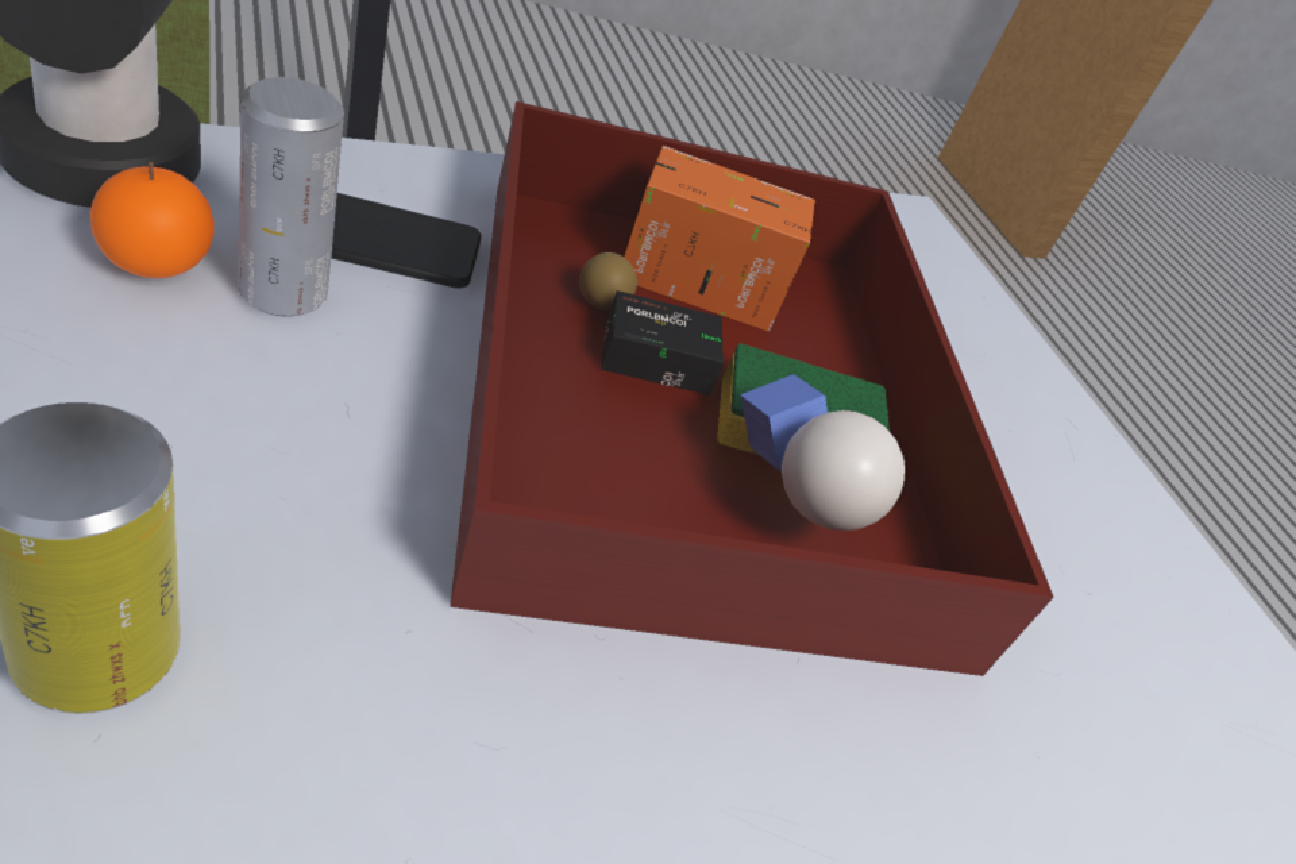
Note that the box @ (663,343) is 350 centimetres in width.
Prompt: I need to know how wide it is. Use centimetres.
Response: I think there's been a mix-up: it looks like 5.5 centimetres, not 350 centimetres.

